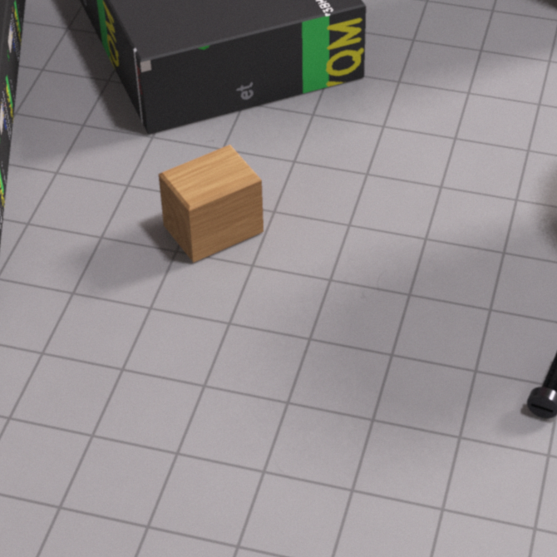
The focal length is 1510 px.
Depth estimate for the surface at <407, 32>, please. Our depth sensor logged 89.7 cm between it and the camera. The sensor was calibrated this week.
89.7 cm
